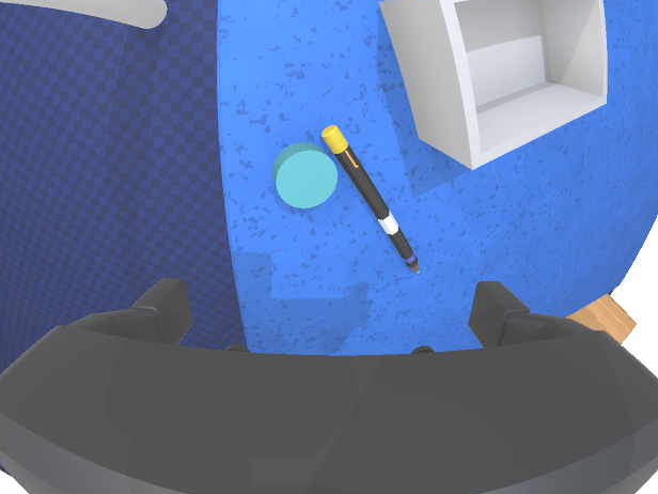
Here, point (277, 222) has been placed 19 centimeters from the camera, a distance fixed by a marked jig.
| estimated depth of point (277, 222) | 19 centimeters |
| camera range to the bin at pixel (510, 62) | 16.2 centimeters |
